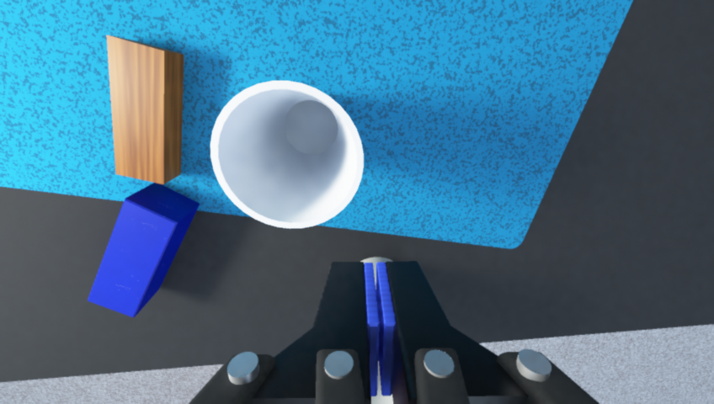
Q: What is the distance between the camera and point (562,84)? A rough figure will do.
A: ~21 cm
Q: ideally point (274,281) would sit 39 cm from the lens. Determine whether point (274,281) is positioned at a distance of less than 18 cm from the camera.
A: No
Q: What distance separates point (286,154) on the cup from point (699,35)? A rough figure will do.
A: ~31 cm
